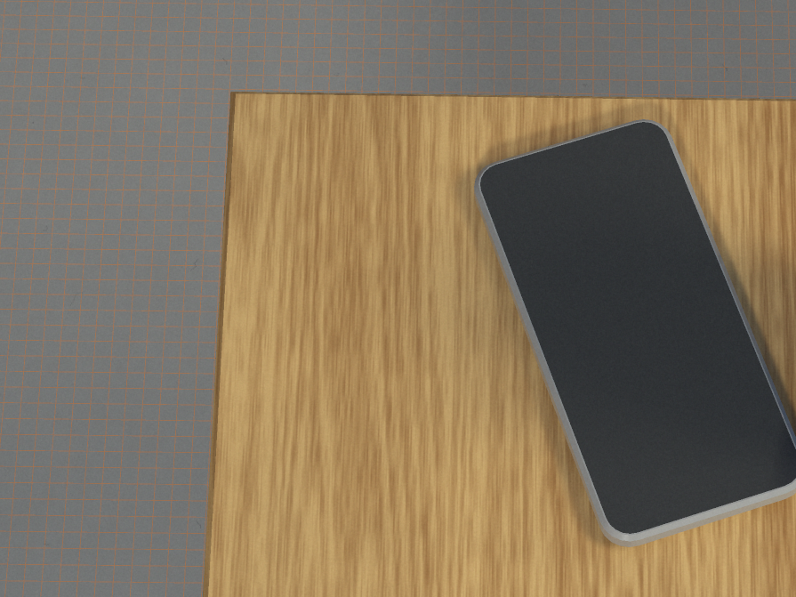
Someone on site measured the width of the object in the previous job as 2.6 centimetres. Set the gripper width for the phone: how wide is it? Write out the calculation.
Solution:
Depth ≈ 108.3 cm
Endpoints: (539, 368), (736, 293)
Apparent size = sqrt((736 - 539)^2 + (368 - 293)^2) = 211 px
Focal length ≈ 3260 px
Real size = depth * apparent size / focal length = 108.3 * 211 / 3260 = 7.0 cm
